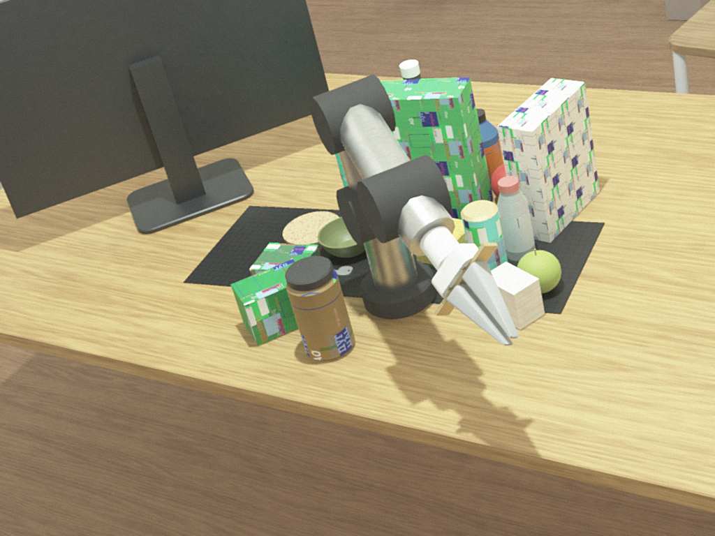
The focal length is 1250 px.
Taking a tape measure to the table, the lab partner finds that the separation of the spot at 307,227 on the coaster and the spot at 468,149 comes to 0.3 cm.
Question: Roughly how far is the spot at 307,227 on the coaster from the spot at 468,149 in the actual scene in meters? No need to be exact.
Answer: It looks closer to 0.3 metres, so I'd double-check that 0.3 cm.

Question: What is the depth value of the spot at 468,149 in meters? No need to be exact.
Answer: Roughly 1.9 metres.

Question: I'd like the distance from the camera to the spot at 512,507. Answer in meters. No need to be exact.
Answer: That's 2.4 metres.

